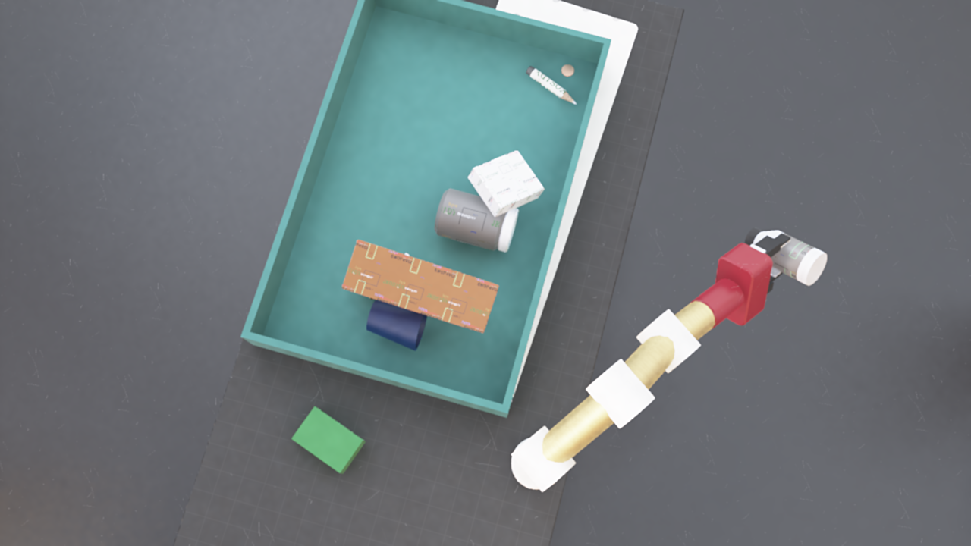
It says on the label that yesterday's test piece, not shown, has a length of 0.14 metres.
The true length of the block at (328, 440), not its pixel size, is 0.09 metres.
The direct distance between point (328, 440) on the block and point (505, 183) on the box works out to 0.46 metres.
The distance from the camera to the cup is 1.39 metres.
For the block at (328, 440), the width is 0.06 metres.
